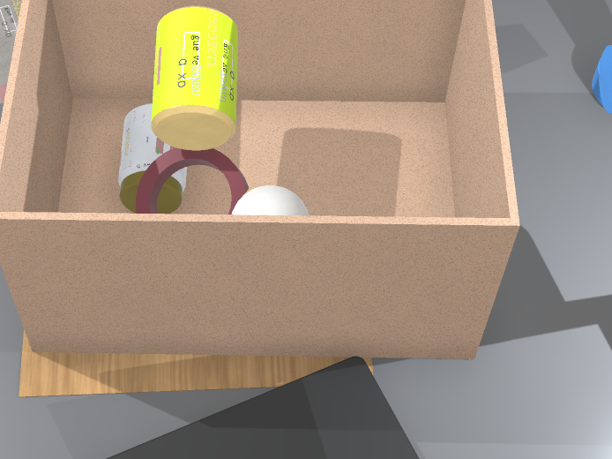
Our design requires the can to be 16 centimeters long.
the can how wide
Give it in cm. 7.2 centimetres
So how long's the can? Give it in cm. 12.6 centimetres
